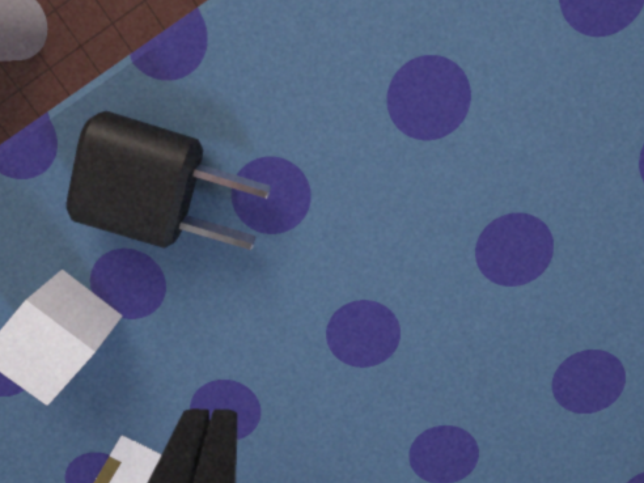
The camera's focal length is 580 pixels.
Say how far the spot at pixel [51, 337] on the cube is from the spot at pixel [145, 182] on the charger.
approximately 1.7 inches
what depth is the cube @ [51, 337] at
approximately 5.2 inches
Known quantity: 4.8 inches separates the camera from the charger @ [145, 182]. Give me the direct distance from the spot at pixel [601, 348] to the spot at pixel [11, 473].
approximately 6.5 inches
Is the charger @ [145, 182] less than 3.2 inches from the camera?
no
